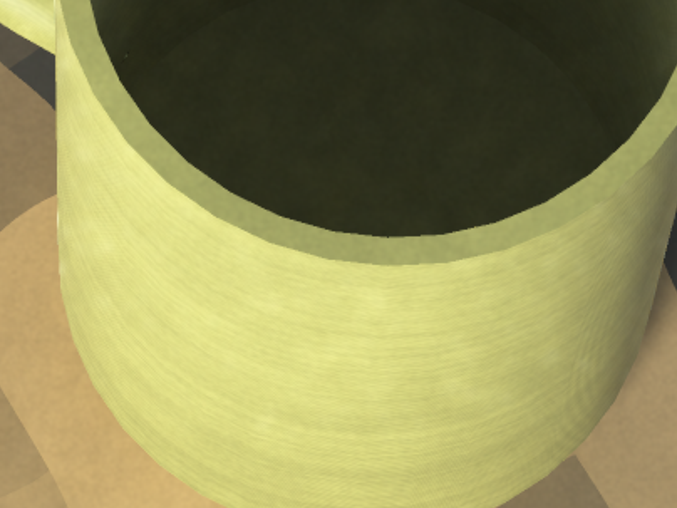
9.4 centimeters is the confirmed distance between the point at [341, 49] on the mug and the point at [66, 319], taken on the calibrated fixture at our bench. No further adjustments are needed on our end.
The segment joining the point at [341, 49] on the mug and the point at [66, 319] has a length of 9.4 centimeters.
